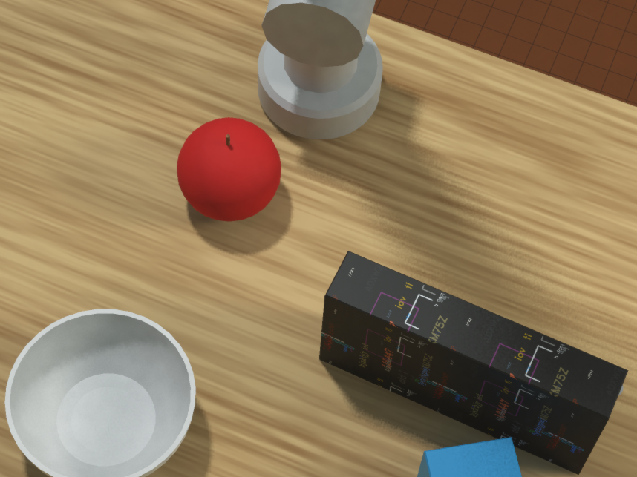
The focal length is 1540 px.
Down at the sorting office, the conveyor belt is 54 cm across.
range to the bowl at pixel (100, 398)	97 cm.
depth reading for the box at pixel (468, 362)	90 cm.
